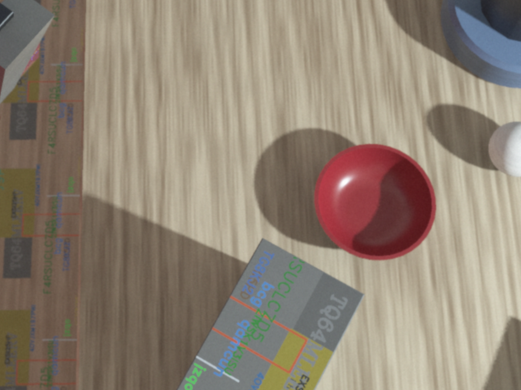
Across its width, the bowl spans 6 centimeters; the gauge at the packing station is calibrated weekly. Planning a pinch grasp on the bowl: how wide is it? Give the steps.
Actual size: about 6.0 cm (your figure)
So the width is 6.0 cm.
